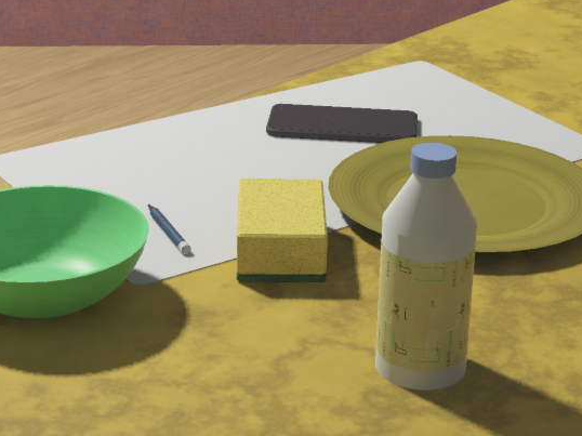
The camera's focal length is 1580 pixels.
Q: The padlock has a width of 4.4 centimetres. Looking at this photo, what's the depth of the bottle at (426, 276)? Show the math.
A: Actual size ≈ 6.3 cm
Edge pixels: (379, 263), (472, 269)
Apparent size = √((472 − 379)² + (269 − 263)²) = 93 px
Depth = focal length × actual size ÷ apparent size = 1580 × 6.3 ÷ 93 = 107.0 cm
